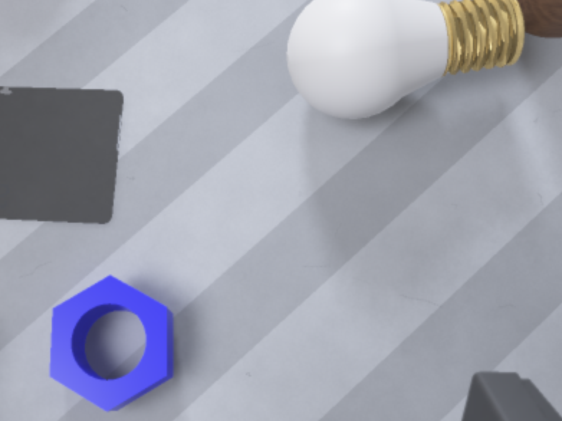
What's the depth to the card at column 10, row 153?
About 26.3 cm.
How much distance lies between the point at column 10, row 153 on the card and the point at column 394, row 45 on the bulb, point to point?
About 14.6 cm.
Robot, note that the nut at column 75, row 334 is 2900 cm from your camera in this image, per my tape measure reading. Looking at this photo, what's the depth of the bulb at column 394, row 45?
About 23.5 cm.
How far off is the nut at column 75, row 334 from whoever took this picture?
It looks closer to 23.2 cm, so I'd double-check that 2900 cm.
